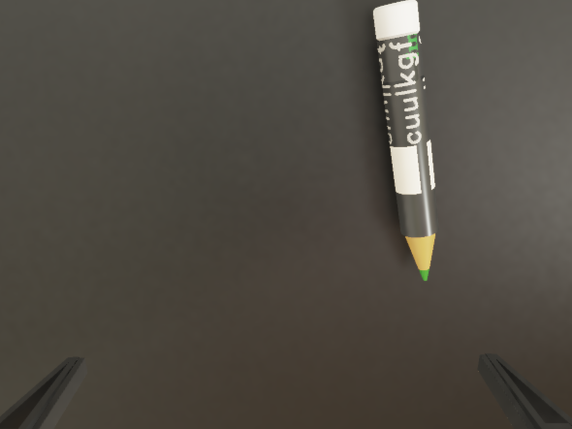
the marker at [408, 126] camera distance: 0.2 meters
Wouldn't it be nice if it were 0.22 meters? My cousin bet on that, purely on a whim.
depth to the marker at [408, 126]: 0.2 meters
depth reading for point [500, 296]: 0.24 meters
